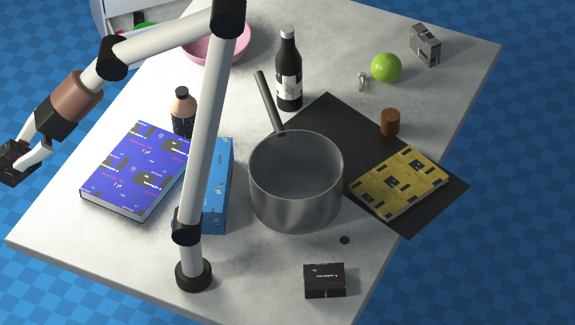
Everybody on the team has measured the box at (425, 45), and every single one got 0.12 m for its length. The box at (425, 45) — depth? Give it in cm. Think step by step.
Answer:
Actual span = 12.0 cm (as stated)
Opposite edges: (410, 30), (439, 59)
Span in pixels = √((439 − 410)² + (59 − 30)²) = 41 px
Focal length ≈ 1300 px
Depth = focal length × actual span ÷ span in pixels = 1300 × 12.0 ÷ 41 = 380.5 cm
